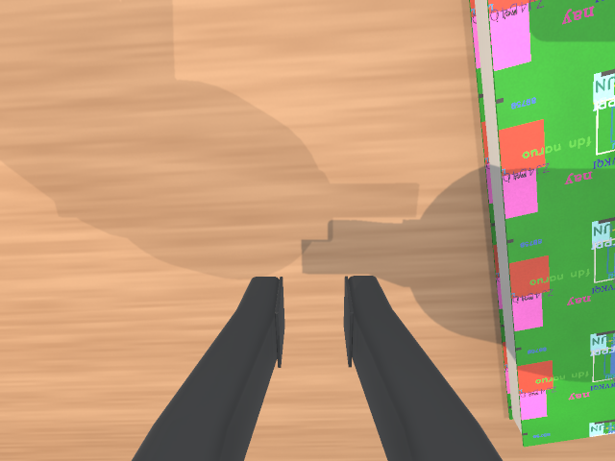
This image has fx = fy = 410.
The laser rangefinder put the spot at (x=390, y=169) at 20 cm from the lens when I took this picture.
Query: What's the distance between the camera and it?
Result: From what you told me, 20 cm.
